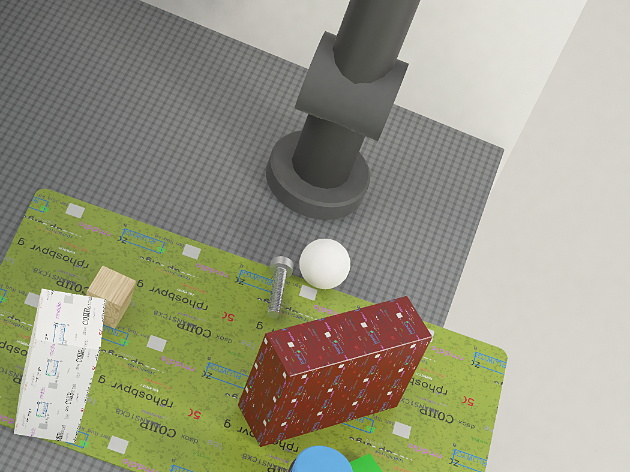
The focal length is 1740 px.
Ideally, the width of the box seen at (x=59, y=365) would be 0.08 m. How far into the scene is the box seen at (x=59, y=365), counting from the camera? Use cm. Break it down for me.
Actual span ≈ 7.6 cm
Edges: (26, 359), (93, 373)
Span in the image = √((93 − 26)² + (373 − 359)²) = 68 px
Depth = focal length × actual span / span in the image = 1740 × 7.6 / 68 = 194.5 cm
